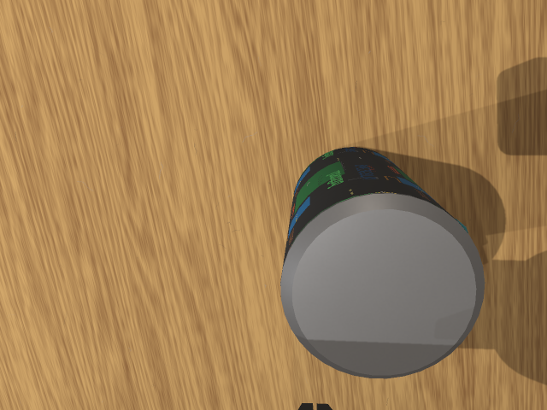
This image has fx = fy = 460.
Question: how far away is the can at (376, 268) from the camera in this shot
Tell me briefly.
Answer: The can at (376, 268) has a depth from the camera of 144 millimeters.

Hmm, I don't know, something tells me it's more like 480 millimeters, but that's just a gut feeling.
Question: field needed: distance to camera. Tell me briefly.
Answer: The can at (376, 268) sits 144 millimeters from the camera.

